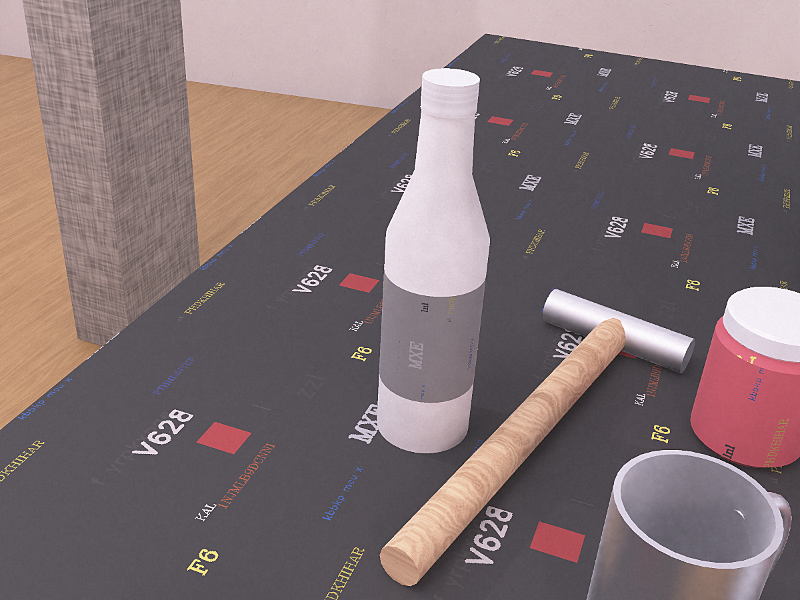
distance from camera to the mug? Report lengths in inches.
16.6 inches
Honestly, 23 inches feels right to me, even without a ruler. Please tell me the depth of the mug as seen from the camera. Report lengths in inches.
16.6 inches
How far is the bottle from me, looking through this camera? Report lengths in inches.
19.6 inches
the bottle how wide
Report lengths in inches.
2.3 inches
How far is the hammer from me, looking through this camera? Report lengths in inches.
21.8 inches
